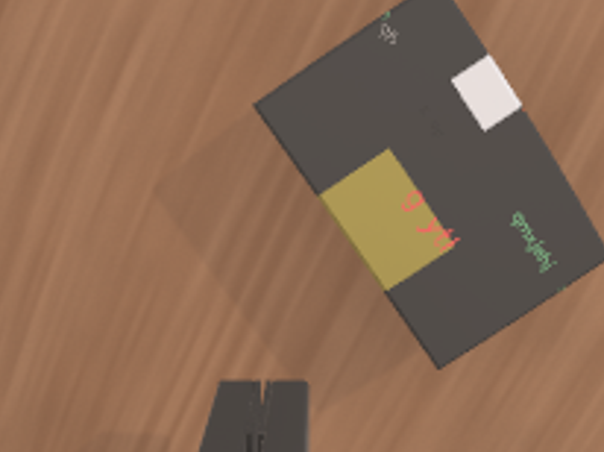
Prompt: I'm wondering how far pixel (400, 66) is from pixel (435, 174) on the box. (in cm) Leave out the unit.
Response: 2

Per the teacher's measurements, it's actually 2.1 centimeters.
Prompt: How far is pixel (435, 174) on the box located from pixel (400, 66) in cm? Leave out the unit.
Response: 2.1

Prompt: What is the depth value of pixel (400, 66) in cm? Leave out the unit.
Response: 13.3

